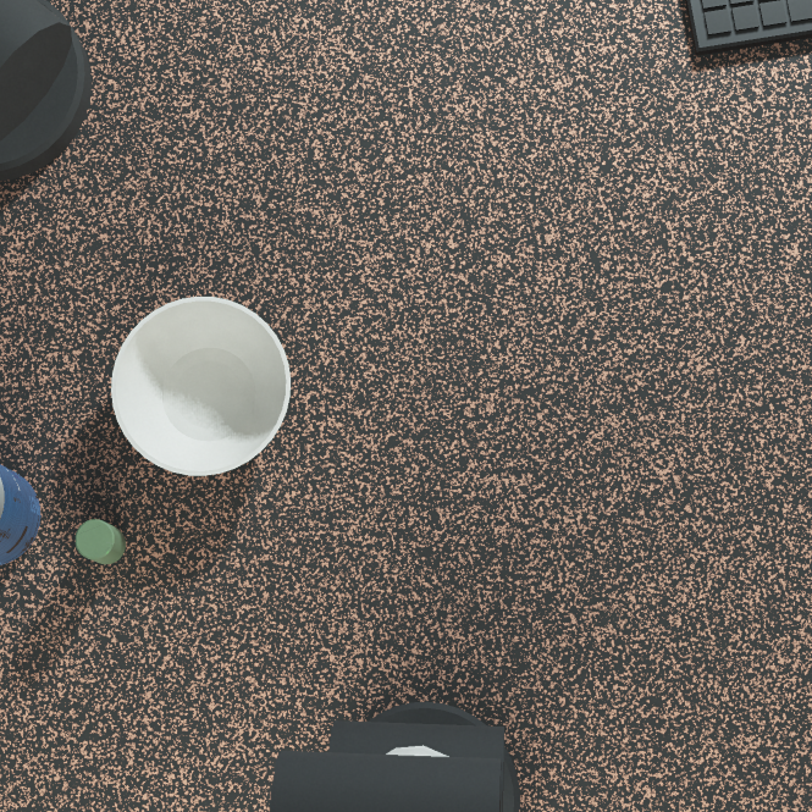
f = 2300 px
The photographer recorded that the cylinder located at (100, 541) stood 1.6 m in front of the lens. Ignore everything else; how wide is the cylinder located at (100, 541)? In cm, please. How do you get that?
Depth = 160.0 cm, as given
Endpoints: (92, 559), (109, 524)
Apparent size = sqrt((109 - 92)^2 + (559 - 524)^2) = 39 px
Real size = depth * apparent size / focal length = 160.0 * 39 / 2300 = 2.7 cm
